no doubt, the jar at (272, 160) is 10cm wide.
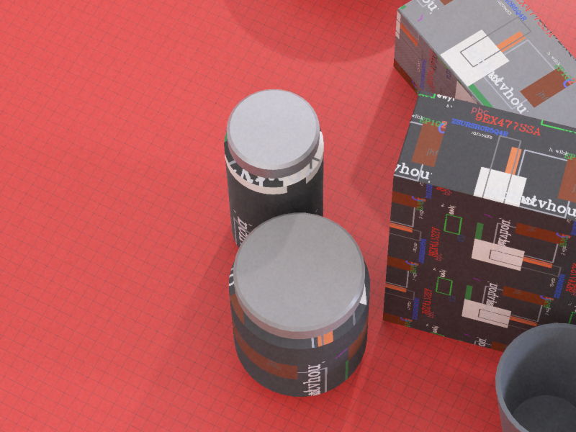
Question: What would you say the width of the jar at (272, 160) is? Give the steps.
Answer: Actual span = 10.0 cm (from the question)
So the width is 10.0 cm.
